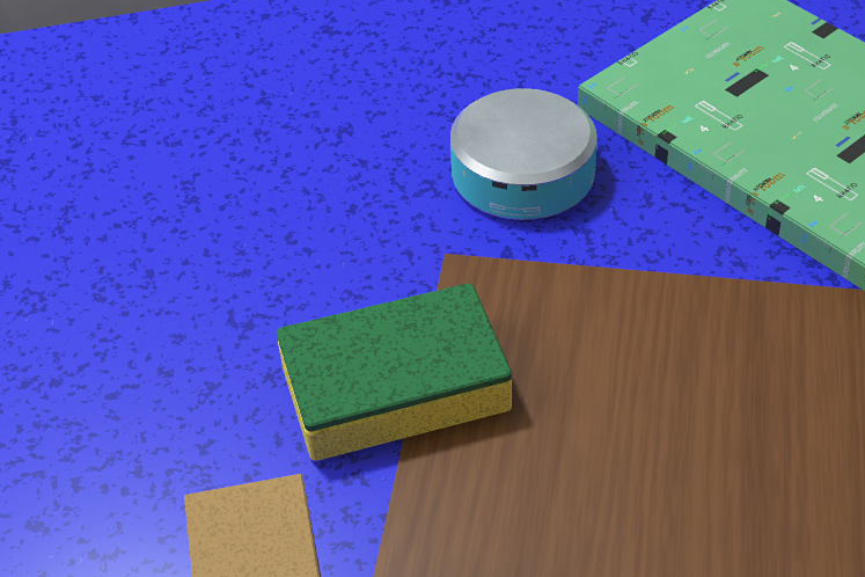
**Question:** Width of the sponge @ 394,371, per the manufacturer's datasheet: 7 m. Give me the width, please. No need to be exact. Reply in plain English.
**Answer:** That 7 m doesn't fit this picture. I'd estimate 7 cm.

